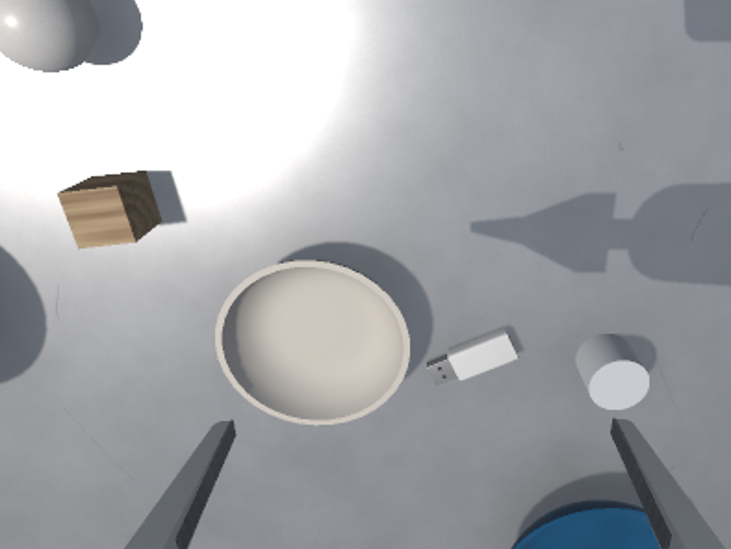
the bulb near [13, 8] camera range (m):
0.176
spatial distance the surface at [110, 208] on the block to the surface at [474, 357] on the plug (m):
0.169
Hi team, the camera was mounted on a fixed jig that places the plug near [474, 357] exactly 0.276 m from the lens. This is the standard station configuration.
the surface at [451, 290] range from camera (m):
0.269
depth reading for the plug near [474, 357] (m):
0.276
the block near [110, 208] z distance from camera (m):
0.237
